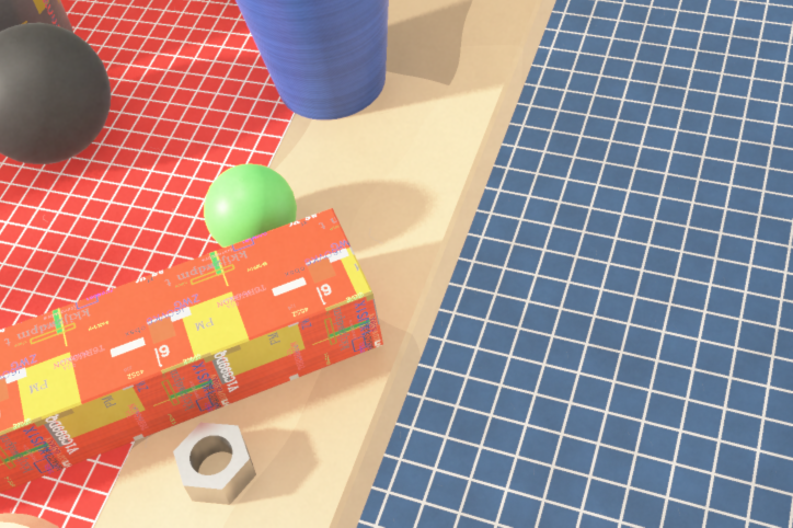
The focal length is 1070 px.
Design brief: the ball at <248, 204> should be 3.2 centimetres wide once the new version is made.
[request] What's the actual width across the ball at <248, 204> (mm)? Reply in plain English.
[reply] In reality, the ball at <248, 204> is 37 mm wide.
